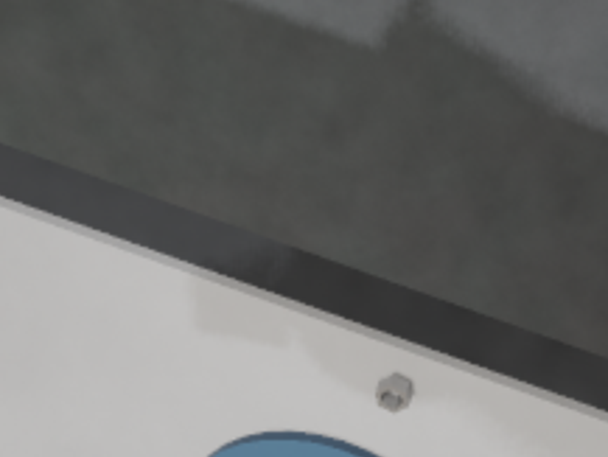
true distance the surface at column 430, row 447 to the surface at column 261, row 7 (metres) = 0.78
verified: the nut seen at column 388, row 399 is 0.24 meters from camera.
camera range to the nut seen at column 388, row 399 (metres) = 0.24
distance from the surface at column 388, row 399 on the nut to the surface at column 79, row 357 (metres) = 0.11
